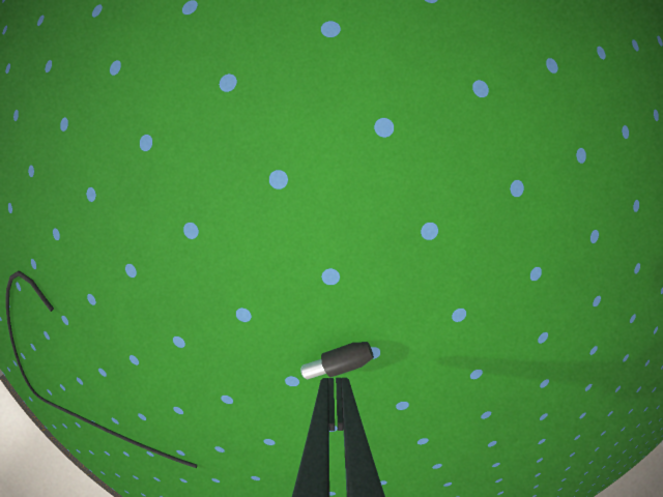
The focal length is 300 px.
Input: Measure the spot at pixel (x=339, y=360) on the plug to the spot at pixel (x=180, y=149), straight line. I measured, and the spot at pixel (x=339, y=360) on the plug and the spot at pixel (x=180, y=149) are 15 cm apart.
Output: 15 cm
